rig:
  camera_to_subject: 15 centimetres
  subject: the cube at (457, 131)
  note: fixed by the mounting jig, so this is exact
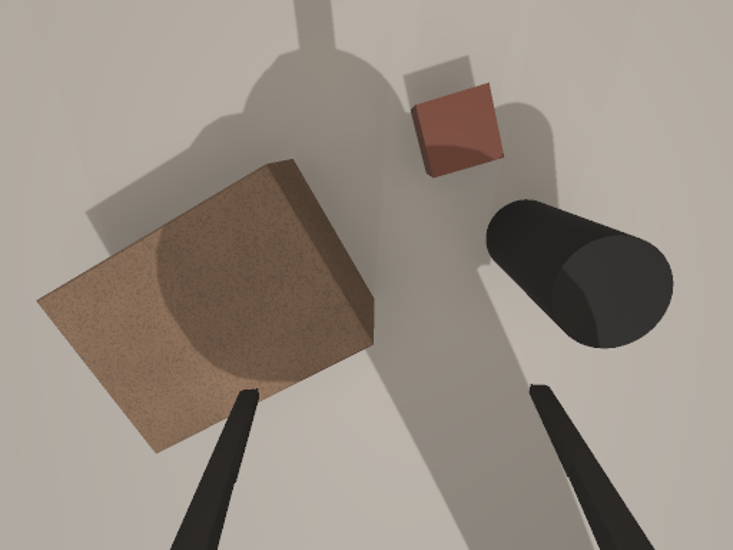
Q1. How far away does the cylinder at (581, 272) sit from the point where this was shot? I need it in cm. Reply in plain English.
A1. Relative to the camera, the cylinder at (581, 272) sits at a depth of 11.3 centimetres.

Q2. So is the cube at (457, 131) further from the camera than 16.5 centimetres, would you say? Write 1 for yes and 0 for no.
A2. 0

